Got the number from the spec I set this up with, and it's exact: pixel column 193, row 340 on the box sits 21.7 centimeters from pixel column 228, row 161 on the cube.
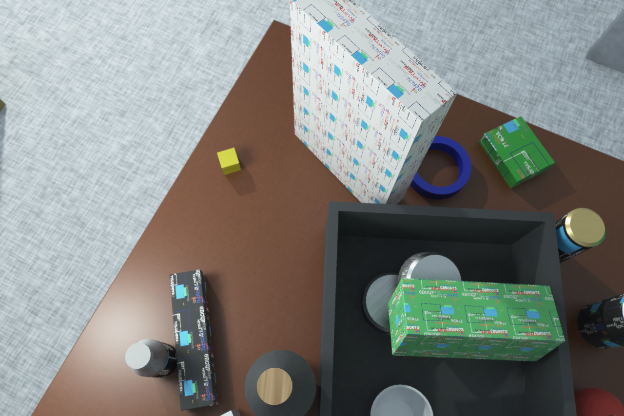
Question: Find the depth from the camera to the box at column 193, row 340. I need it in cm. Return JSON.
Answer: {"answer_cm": 55.6}

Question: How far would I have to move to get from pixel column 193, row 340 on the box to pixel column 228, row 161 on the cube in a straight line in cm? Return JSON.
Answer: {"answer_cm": 21.7}

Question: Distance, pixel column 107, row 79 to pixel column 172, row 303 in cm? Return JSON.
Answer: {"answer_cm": 101.7}

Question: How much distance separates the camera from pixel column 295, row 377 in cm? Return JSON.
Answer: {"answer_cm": 39.8}

